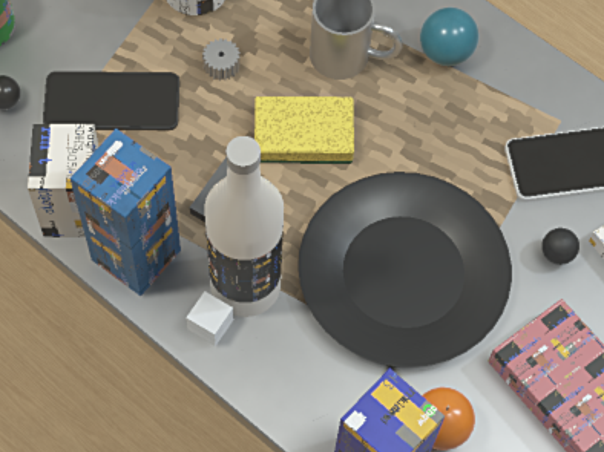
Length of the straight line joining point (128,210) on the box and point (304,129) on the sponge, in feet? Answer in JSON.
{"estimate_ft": 1}

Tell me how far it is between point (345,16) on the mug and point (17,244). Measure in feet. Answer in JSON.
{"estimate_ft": 2.7}

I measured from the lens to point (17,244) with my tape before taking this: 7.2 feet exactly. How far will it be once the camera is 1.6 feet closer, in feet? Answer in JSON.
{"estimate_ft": 5.6}

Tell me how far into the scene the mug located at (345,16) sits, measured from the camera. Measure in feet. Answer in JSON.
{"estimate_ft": 5.3}

